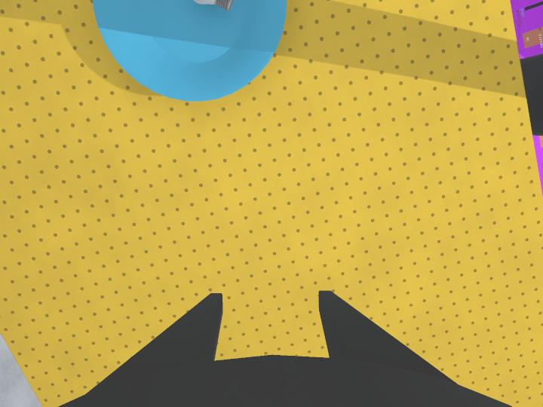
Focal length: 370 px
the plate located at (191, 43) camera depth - 12 inches
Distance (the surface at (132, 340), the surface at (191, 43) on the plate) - 11 inches
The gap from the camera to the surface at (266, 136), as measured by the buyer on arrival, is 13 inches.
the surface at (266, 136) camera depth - 13 inches
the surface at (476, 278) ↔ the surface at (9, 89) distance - 18 inches
